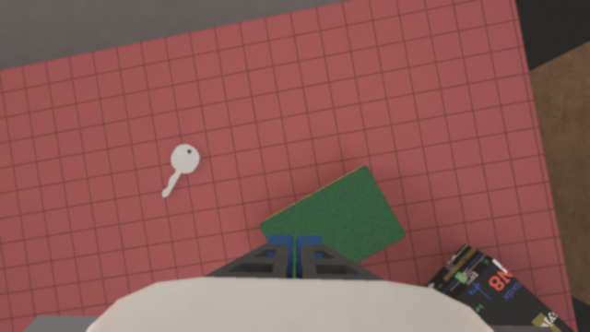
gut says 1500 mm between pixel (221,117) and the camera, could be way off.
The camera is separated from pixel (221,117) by 347 mm.
